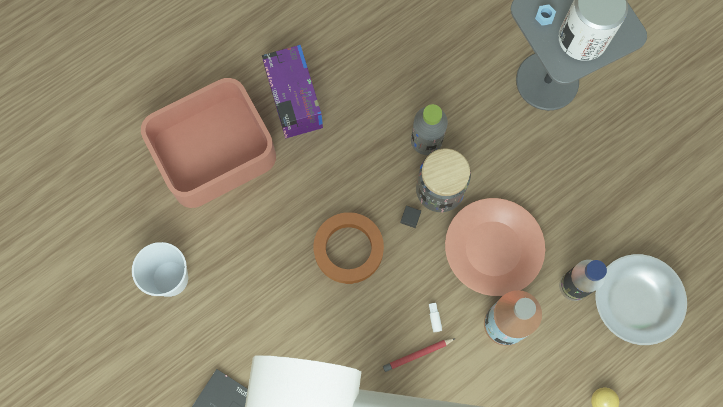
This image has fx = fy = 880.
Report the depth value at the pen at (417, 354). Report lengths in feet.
4.6 feet
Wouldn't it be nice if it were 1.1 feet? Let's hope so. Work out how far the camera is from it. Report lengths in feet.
4.6 feet
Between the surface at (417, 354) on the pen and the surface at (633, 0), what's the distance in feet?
2.5 feet
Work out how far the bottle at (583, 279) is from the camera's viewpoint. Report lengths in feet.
4.4 feet
